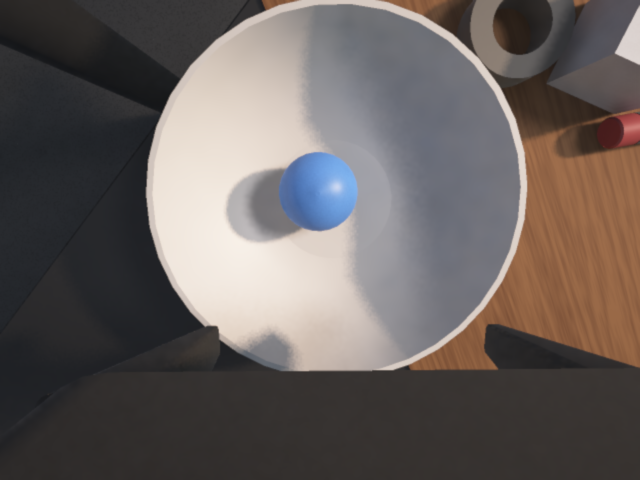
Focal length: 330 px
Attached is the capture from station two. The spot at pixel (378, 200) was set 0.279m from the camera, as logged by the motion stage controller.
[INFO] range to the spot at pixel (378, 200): 0.279m
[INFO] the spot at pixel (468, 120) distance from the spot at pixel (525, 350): 0.157m
